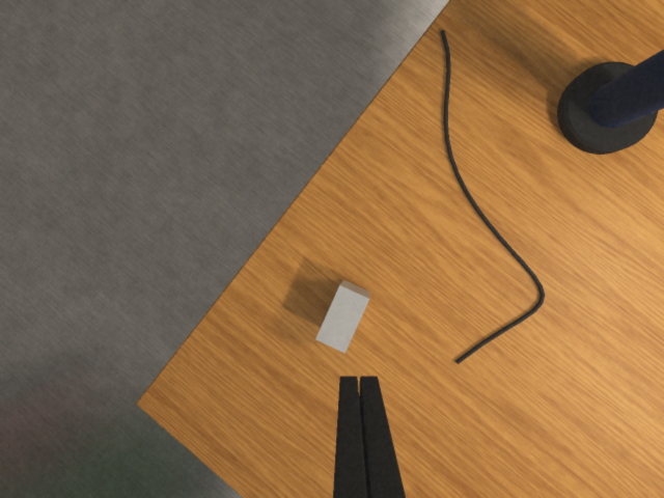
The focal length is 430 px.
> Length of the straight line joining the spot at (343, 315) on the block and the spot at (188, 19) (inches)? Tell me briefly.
approx 45.7 inches
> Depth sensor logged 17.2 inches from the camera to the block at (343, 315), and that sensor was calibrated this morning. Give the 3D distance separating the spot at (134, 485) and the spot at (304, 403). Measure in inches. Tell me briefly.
44.2 inches
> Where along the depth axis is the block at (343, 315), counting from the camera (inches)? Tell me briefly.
The stated value is 17.2 inches.
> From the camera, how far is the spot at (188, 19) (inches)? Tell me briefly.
48.5 inches from the camera.
